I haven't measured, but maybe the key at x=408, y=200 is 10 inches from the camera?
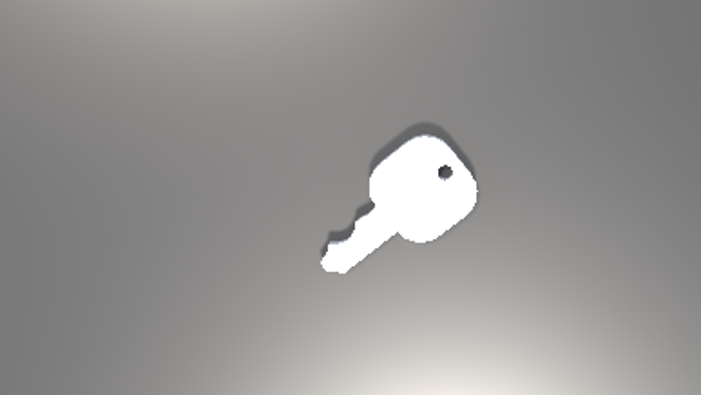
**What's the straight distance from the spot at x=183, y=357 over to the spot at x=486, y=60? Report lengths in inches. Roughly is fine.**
4 inches

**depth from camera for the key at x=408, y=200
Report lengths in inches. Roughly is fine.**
9 inches

